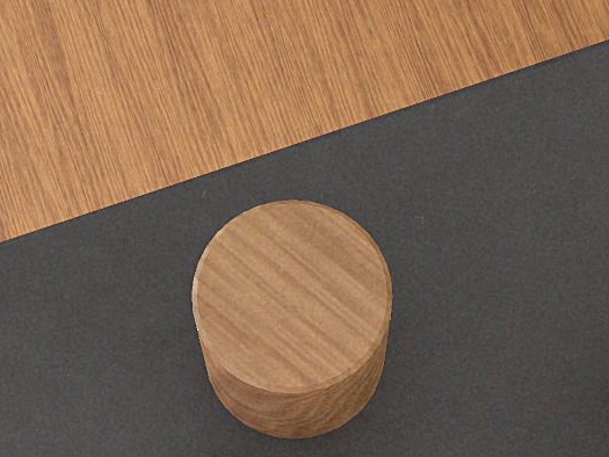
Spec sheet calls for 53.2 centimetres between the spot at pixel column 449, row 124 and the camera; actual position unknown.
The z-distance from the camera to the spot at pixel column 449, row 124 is 46.9 centimetres.
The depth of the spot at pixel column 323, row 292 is 40.4 centimetres.
